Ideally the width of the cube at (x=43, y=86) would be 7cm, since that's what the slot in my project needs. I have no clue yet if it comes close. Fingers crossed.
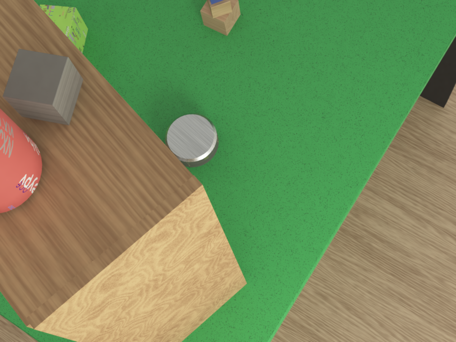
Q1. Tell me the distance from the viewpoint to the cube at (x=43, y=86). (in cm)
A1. 61.1

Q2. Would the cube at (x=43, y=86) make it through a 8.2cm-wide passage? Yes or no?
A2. Yes

